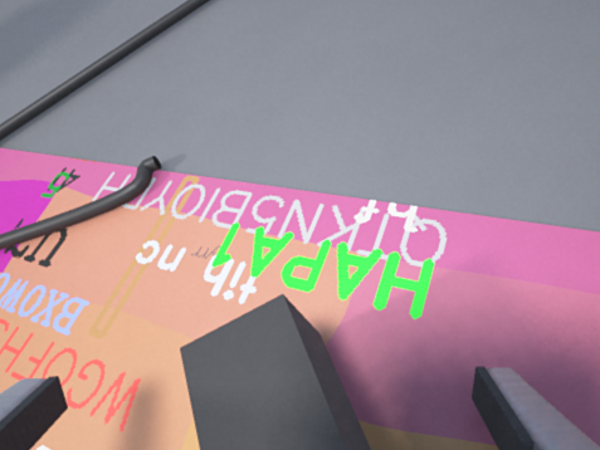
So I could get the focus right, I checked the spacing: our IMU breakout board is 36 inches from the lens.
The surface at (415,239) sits 4 inches from the camera.
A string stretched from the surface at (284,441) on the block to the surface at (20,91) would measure 10.3 inches.
